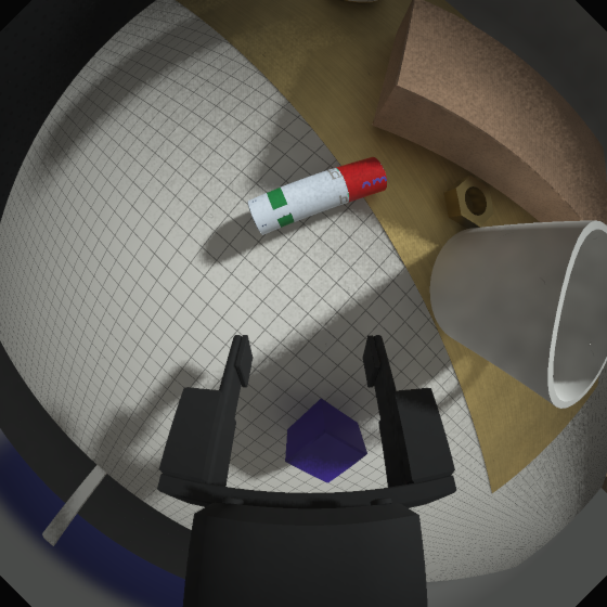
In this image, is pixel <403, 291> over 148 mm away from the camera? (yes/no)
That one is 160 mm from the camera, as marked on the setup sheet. Yes.
